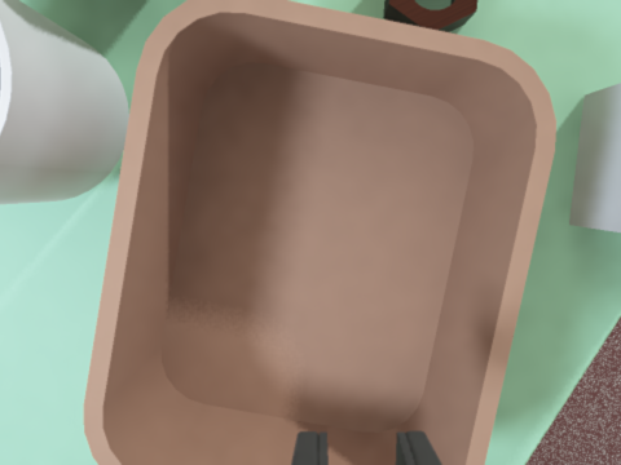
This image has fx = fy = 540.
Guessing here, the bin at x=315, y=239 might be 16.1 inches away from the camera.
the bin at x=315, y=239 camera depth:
10.2 inches.
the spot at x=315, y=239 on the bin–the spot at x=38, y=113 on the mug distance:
5.1 inches.
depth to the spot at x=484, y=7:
9.9 inches.
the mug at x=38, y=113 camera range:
6.9 inches.
